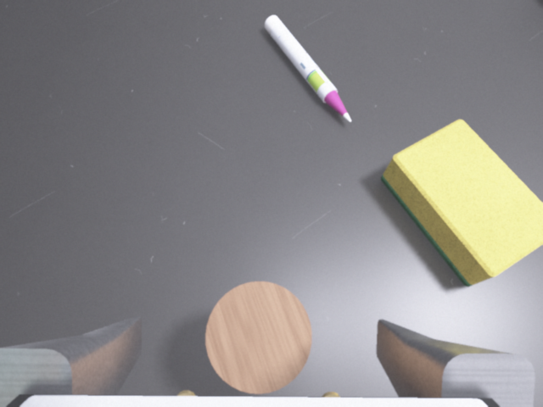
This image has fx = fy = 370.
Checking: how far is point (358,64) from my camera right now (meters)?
I'd estimate 0.339 m.
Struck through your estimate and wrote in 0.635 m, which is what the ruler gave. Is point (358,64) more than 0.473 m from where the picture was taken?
Yes.
